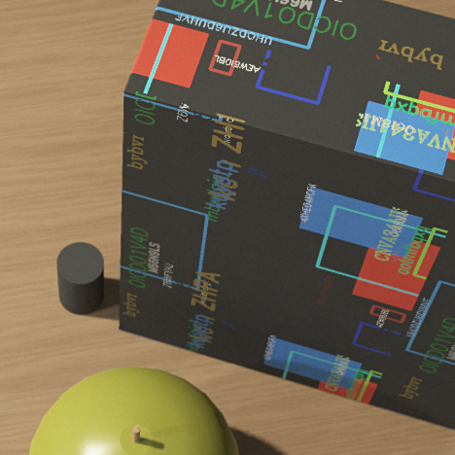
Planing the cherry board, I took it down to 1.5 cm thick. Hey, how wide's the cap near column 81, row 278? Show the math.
Depth ≈ 54.7 cm
Edge pixels: (57, 278), (103, 278)
Apparent span = 103 - 57 = 46 px
Focal length ≈ 1380 px
True span = depth · apparent span / focal length = 54.7 · 46 / 1380 = 1.8 cm
